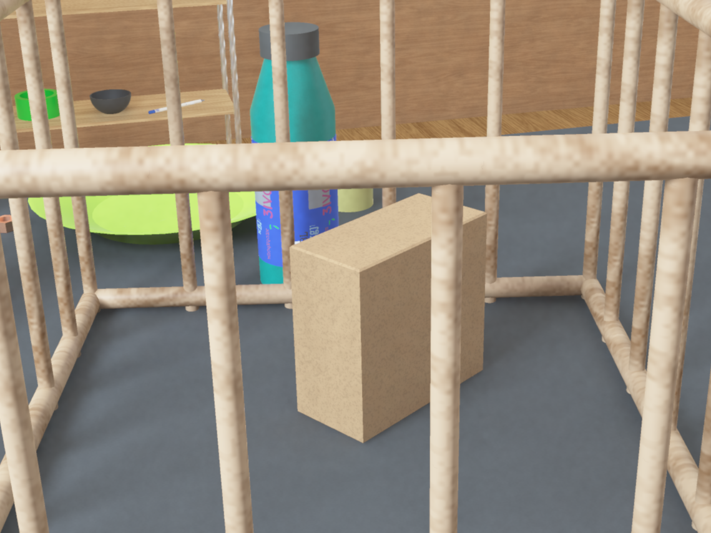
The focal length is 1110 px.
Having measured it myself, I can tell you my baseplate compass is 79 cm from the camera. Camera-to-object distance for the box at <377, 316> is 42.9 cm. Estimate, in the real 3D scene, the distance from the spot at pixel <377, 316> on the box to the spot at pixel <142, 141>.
From the spot at pixel <377, 316> on the box to the spot at pixel <142, 141> it is 353.4 cm.
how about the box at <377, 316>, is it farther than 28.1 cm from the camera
Yes.
